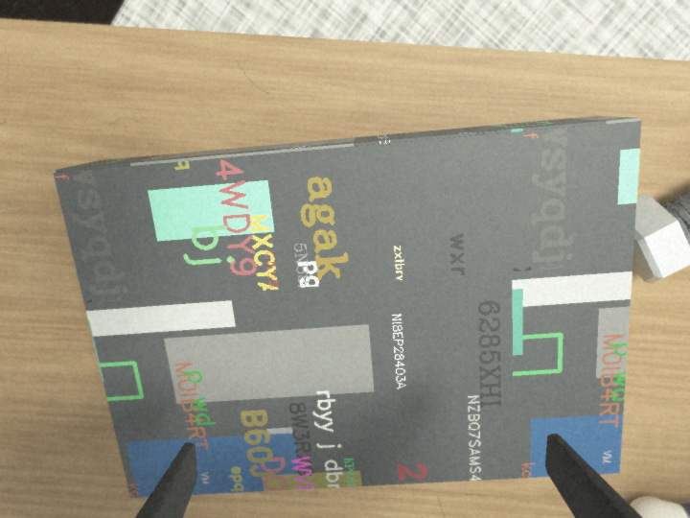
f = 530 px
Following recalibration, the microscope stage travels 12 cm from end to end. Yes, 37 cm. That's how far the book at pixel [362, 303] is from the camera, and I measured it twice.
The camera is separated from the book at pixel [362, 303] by 37 cm.
